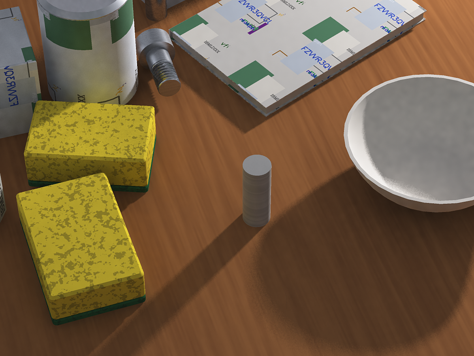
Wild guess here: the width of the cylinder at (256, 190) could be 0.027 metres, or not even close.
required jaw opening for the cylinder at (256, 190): 0.021 metres.
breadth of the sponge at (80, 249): 0.071 metres.
